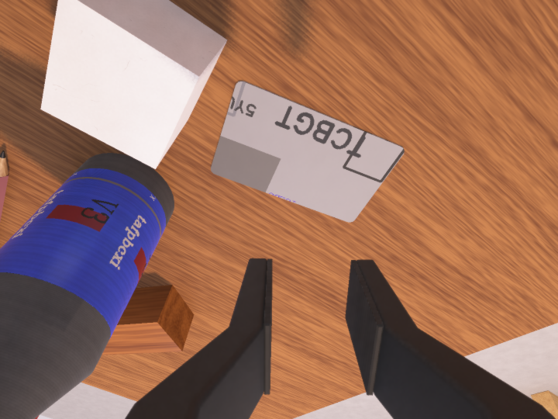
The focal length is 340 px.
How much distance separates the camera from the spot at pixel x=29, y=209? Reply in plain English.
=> Approximately 217 mm.
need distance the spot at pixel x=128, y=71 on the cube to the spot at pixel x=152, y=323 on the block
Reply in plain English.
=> Around 177 mm.
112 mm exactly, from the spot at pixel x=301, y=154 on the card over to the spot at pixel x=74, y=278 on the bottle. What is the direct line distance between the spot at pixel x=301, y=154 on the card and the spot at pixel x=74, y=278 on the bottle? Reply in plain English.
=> 112 mm, as you mentioned.
